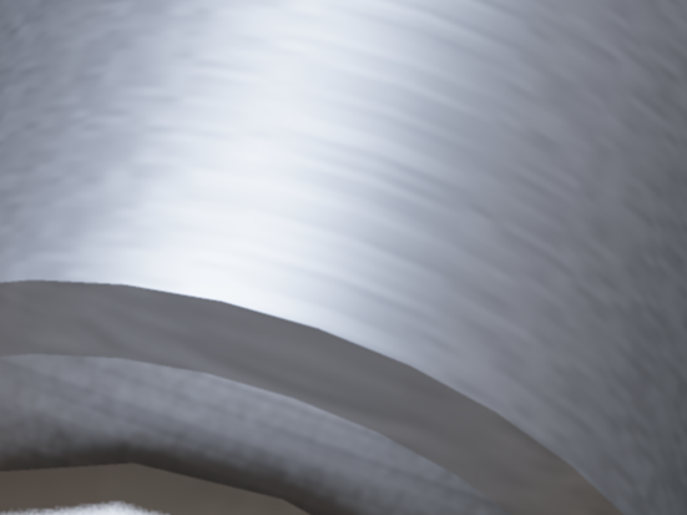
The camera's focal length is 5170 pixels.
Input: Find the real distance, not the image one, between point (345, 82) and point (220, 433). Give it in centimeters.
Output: 2.3 cm.
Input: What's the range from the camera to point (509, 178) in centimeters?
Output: 30.4 cm.
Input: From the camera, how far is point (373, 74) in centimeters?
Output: 30.5 cm.
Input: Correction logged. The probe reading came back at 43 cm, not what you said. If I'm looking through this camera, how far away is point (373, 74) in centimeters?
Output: 43 cm.
